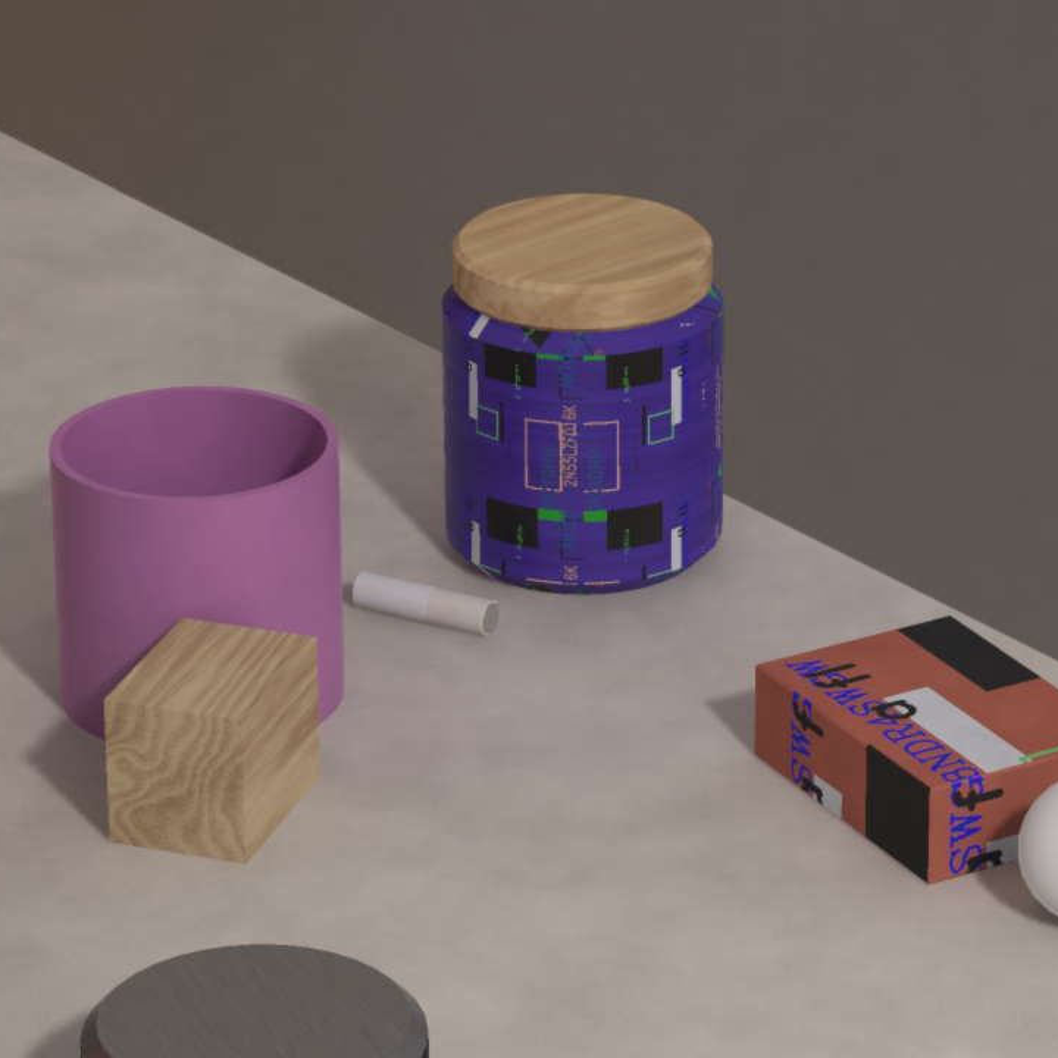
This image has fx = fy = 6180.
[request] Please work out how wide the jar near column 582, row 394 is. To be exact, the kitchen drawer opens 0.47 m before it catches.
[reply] 0.08 m.
